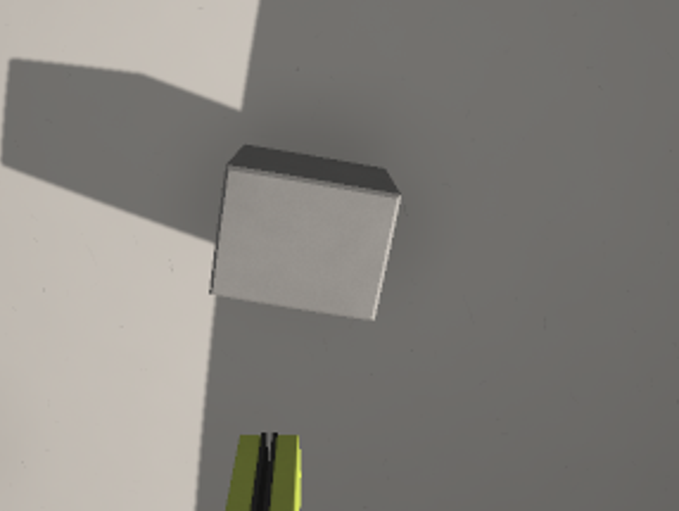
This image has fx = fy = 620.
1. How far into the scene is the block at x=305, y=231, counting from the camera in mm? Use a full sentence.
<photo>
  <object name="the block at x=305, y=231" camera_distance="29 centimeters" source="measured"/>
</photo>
The distance between the lens and the block at x=305, y=231 is 290mm.
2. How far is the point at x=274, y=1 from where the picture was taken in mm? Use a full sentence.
The z-distance from the camera to the point at x=274, y=1 is 327mm.
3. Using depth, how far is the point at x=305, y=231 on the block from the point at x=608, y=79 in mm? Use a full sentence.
A string stretched from the point at x=305, y=231 on the block to the point at x=608, y=79 would measure 215mm.
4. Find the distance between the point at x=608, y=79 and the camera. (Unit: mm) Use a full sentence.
Seen from the camera, the point at x=608, y=79 lies at a depth of 345mm.
